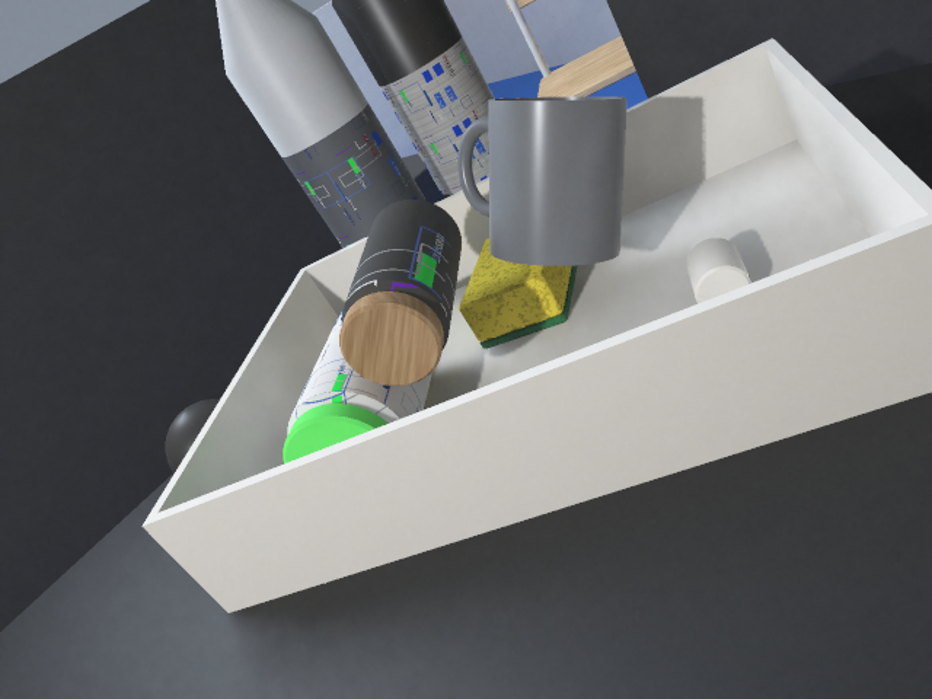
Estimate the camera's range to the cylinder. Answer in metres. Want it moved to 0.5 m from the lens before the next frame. 0.417
